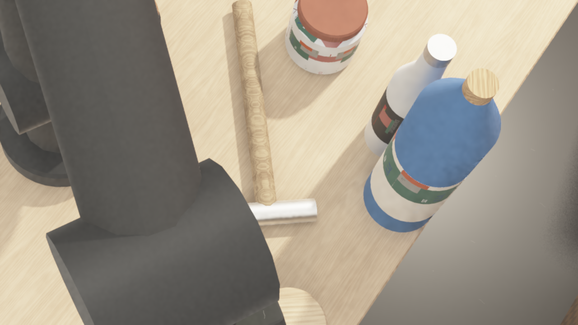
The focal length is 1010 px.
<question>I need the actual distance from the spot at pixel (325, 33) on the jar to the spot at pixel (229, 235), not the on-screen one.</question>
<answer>~22.7 inches</answer>
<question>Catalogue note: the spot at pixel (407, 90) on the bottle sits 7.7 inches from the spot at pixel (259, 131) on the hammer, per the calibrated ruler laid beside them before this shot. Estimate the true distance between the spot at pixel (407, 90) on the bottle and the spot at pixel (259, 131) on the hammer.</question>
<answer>I get 7.7 inches.</answer>
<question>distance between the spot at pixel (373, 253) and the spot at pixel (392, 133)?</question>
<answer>It comes to 5.5 inches.</answer>
